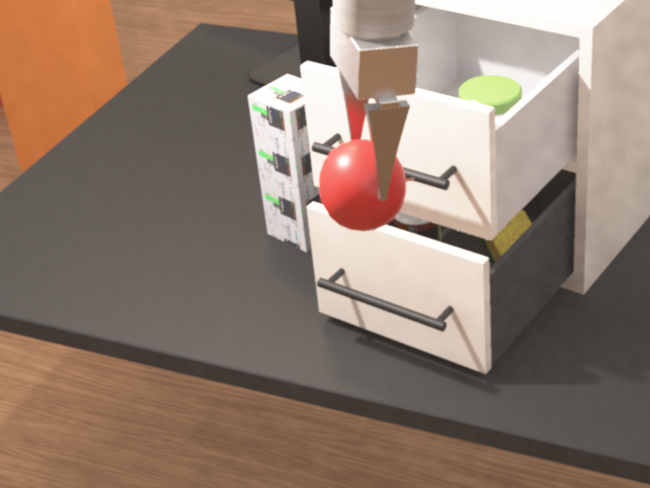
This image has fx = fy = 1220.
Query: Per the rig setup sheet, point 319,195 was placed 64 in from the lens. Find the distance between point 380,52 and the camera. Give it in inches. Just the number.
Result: 39
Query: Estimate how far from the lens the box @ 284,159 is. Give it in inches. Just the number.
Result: 62.2
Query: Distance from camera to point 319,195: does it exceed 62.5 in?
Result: yes
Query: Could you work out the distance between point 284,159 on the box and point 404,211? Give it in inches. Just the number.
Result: 10.8
